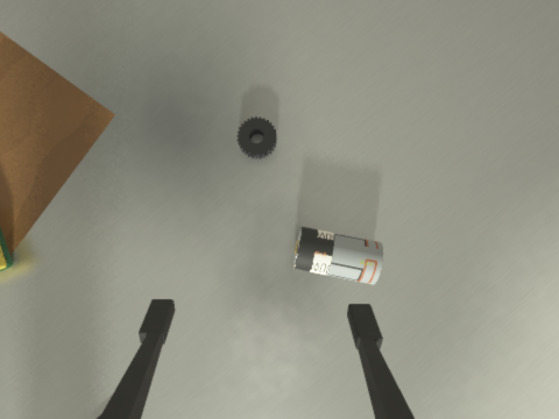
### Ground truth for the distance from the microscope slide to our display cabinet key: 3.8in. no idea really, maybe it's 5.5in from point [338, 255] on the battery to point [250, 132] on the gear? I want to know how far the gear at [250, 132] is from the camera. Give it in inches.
11.3in

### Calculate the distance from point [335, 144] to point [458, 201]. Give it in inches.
4.3in

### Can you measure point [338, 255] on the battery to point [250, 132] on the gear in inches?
4.7in

